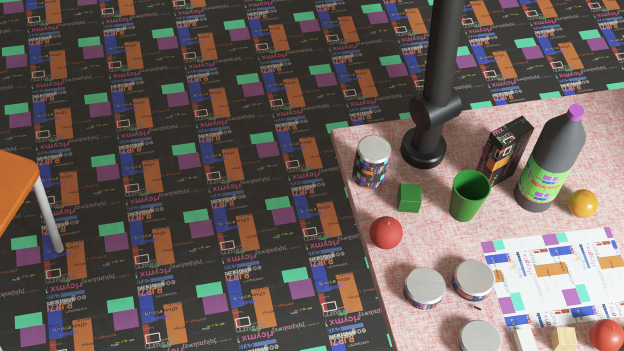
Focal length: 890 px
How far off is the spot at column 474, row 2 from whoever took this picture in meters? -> About 3.63 m from the camera.
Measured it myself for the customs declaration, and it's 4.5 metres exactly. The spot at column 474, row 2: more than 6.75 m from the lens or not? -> No
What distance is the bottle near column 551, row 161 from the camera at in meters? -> 2.24 m.
